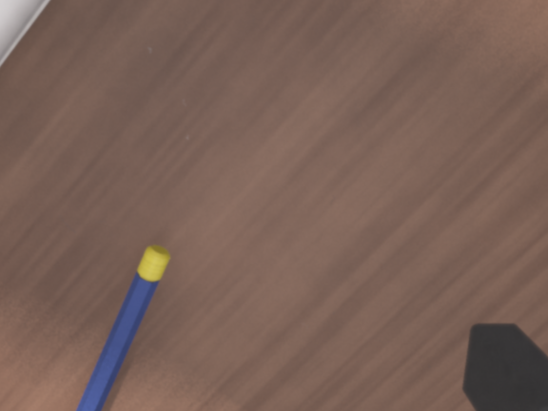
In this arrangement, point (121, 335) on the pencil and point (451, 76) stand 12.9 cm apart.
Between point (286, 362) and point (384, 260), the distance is 4.9 cm.
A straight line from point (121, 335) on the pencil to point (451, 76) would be 12.9 cm long.
